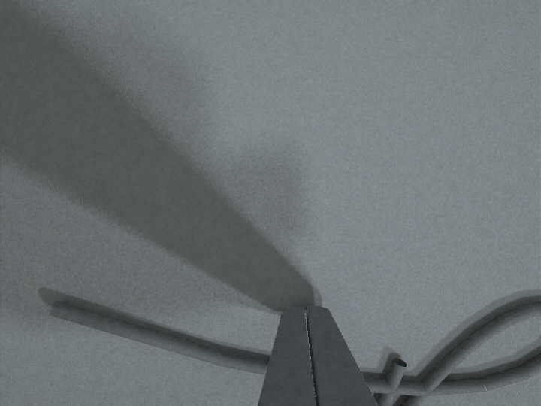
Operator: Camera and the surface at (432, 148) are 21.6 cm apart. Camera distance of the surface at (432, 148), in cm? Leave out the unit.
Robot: 21.6
